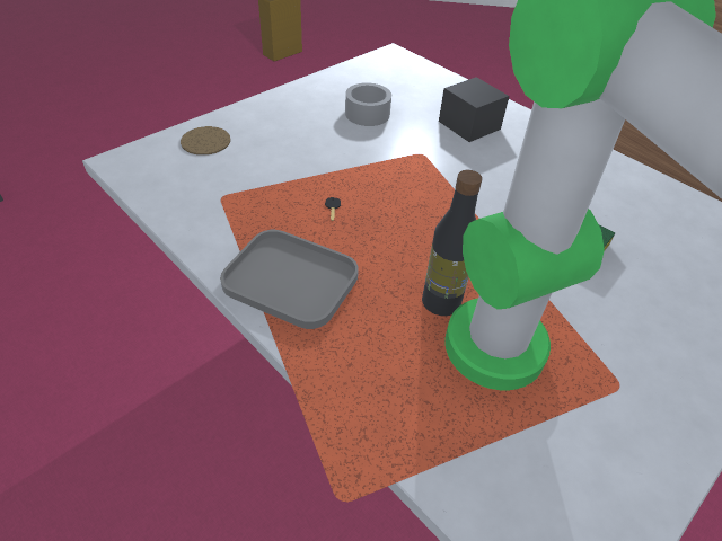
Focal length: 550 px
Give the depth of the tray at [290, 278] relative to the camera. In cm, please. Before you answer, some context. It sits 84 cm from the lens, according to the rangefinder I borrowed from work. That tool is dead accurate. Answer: 84 cm
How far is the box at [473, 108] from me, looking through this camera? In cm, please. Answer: About 108.3 cm
